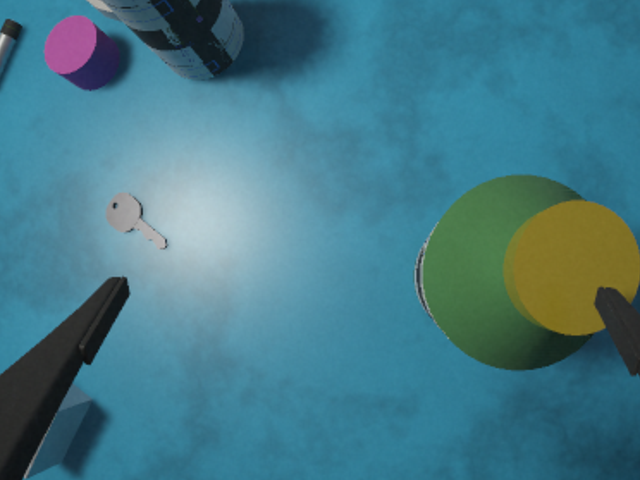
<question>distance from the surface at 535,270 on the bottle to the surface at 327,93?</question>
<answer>235 millimeters</answer>
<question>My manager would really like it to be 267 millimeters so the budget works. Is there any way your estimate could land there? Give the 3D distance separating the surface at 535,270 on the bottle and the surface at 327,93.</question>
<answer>235 millimeters</answer>
